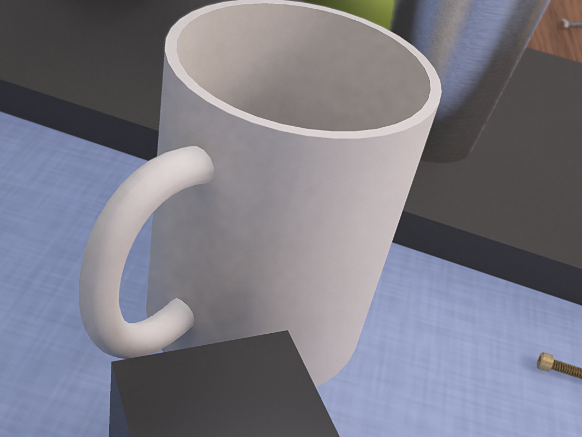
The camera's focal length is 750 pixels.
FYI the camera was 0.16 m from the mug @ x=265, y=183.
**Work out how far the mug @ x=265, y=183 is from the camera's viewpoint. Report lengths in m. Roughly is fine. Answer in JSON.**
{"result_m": 0.16}

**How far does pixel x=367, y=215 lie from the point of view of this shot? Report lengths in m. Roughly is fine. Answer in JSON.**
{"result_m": 0.17}

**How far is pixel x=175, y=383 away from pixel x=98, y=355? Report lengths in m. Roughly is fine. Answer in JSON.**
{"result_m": 0.06}

